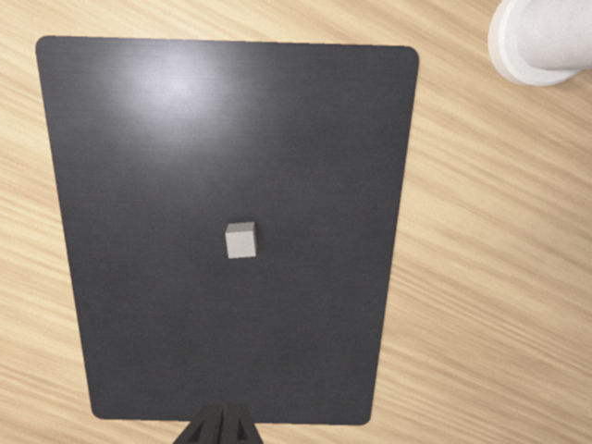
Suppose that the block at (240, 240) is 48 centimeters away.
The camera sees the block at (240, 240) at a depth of 48 centimeters.
